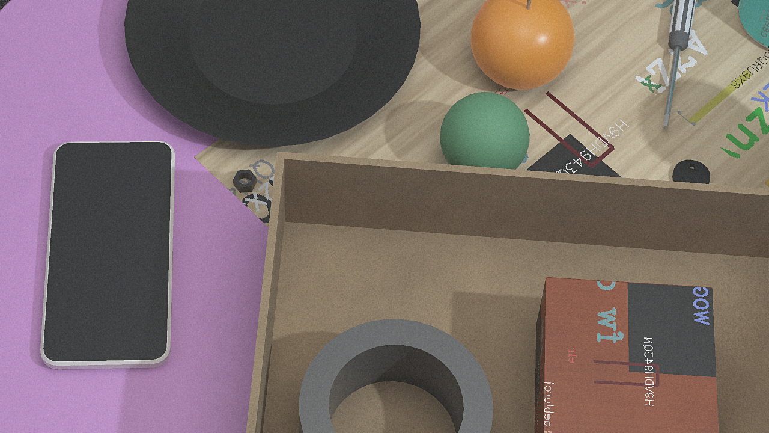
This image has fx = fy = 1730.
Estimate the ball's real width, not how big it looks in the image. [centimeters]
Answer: 5.5 cm
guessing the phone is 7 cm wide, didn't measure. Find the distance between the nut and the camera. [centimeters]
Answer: 110.3 cm
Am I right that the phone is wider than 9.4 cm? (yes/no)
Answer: No
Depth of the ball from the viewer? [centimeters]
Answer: 106.8 cm
